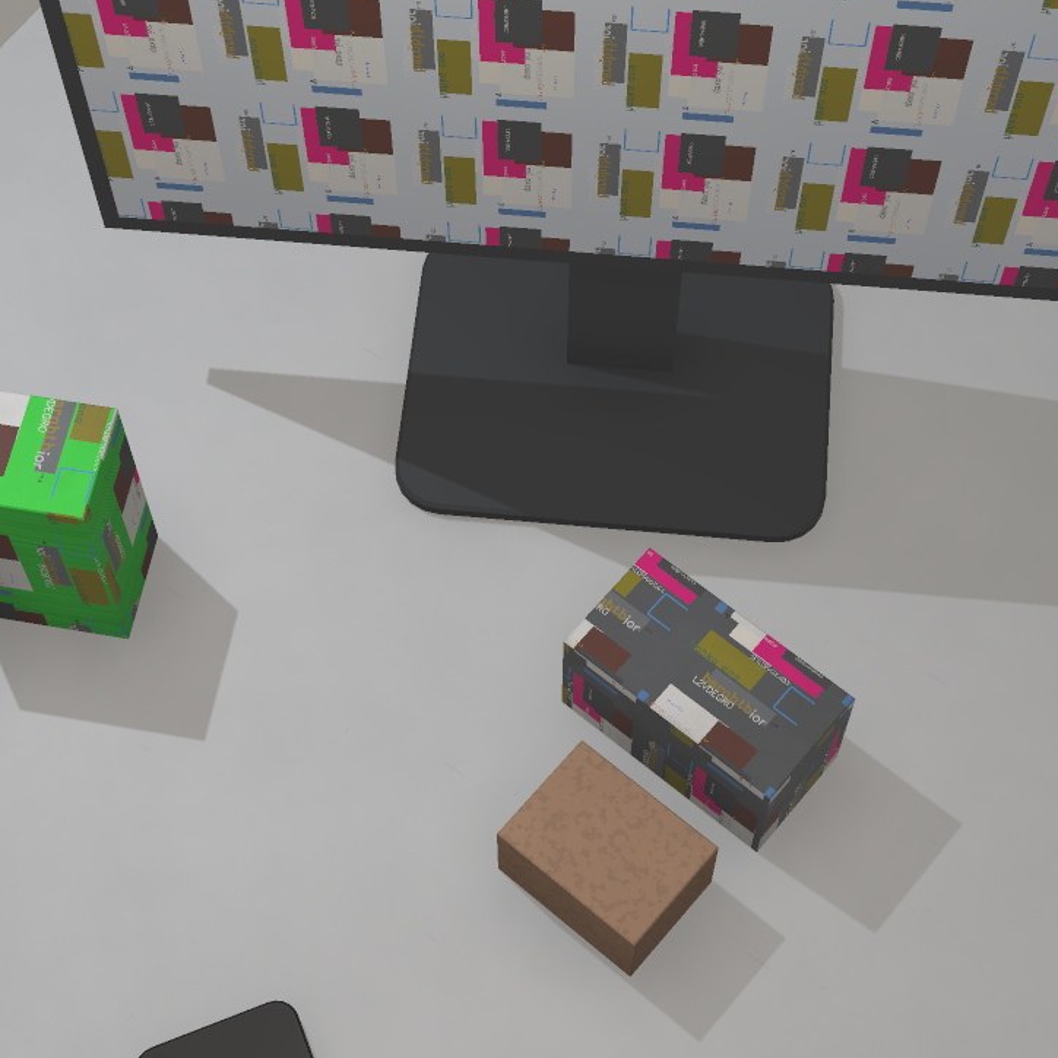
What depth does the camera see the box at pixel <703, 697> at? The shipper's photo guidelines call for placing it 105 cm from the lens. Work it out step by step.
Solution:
Real size ≈ 13.1 cm
Endpoints: (592, 610), (815, 782)
Size in the image = √((815 − 592)² + (782 − 610)²) = 282 px
Focal length ≈ 2270 px
Depth = focal length × real size / size in the image = 2270 × 13.1 / 282 = 105.5 cm
